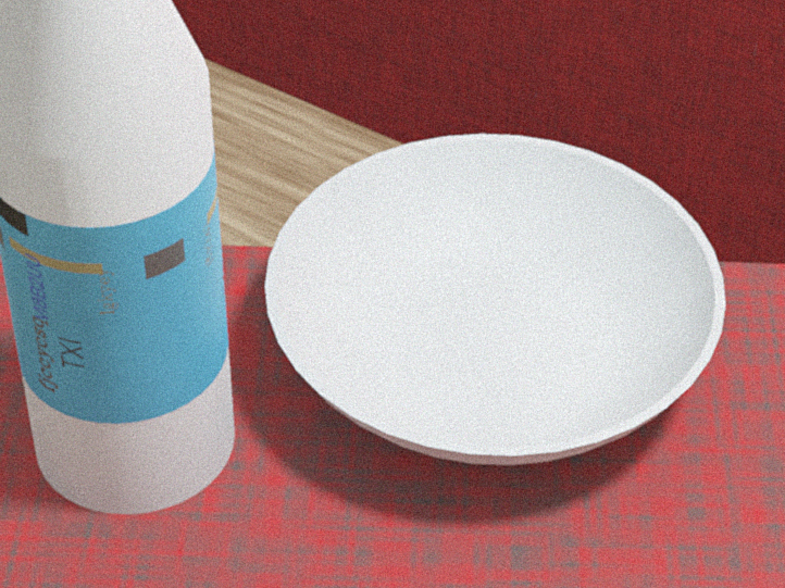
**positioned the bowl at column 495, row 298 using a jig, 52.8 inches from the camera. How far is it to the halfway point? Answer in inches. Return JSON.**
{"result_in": 26.4}

